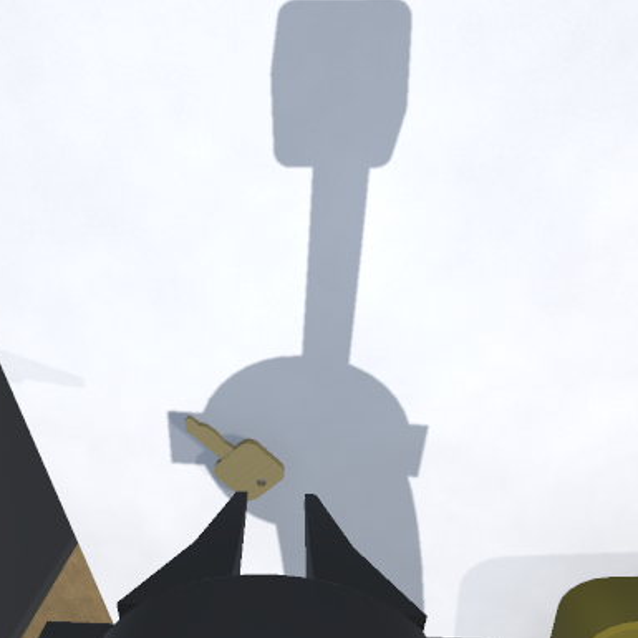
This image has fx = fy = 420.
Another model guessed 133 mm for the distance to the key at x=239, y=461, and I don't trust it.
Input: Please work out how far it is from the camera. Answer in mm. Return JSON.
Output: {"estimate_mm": 162}
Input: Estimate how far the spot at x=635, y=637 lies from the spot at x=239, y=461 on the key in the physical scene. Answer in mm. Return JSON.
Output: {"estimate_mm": 208}
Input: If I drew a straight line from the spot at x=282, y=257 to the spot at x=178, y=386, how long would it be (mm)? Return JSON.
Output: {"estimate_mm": 63}
